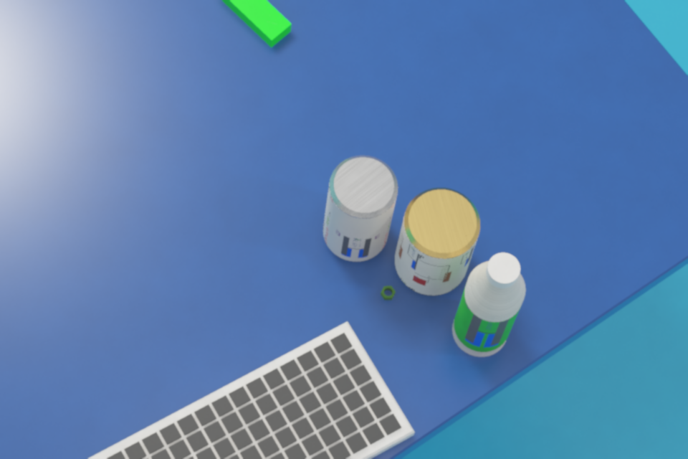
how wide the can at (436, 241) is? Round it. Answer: approx. 7 cm
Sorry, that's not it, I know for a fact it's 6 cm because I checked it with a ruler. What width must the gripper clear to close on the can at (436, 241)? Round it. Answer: 6 cm
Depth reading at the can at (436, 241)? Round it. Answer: approx. 156 cm
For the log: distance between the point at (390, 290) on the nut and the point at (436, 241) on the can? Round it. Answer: approx. 9 cm
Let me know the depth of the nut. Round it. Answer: approx. 164 cm
